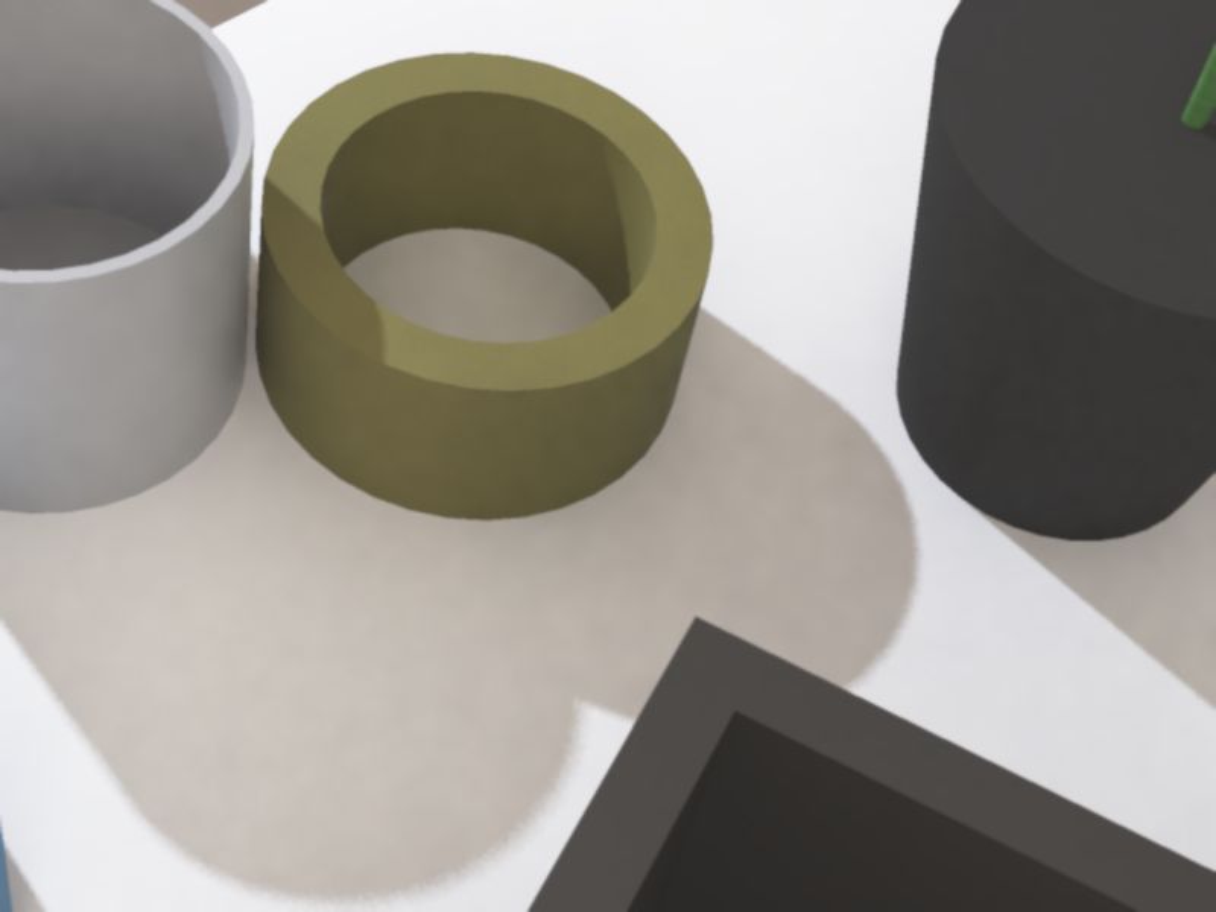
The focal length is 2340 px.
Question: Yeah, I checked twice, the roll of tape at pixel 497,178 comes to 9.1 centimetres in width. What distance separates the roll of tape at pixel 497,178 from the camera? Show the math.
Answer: Actual size ~ 9.1 cm (given)
Edges: (258, 268), (699, 304)
Size in the image = sqrt((699 - 258)**2 + (304 - 268)**2) = 442 px
Distance from the camera = focal length * actual size / size in the image = 2340 * 9.1 / 442 = 48.2 cm
